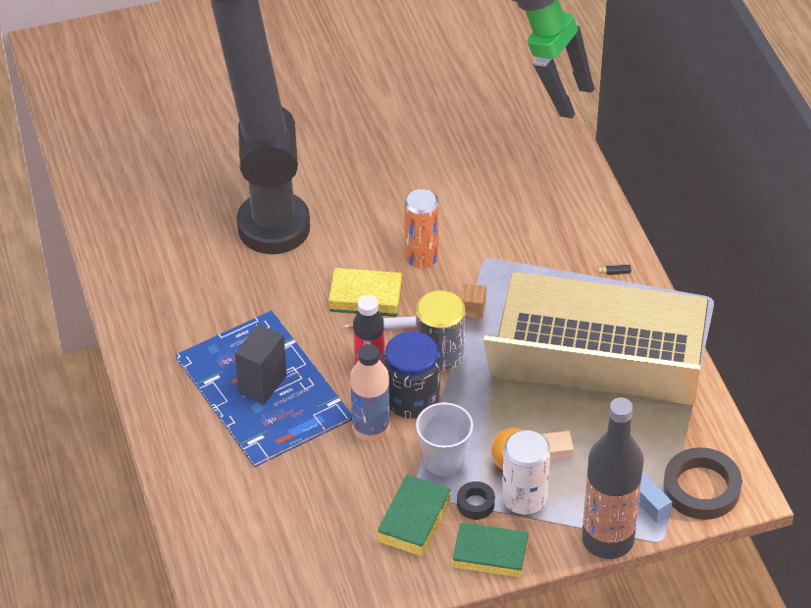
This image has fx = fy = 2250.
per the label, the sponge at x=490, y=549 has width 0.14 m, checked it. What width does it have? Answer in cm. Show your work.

Real span = 14.0 cm, as given
Answer: 14.0 cm
